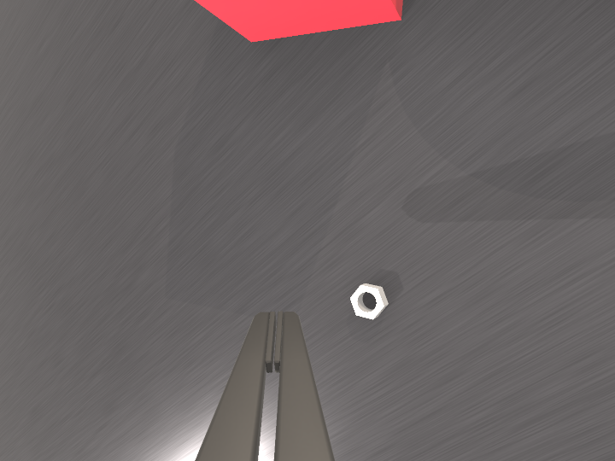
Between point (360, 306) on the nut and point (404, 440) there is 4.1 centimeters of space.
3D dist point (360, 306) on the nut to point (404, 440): 4.1 centimeters
